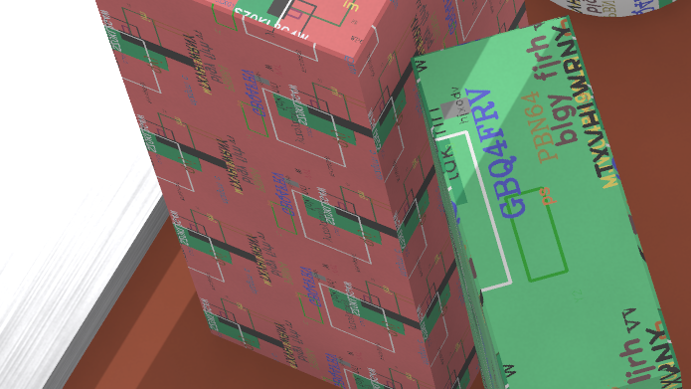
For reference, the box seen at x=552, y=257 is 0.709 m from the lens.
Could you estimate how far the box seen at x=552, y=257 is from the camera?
0.709 m

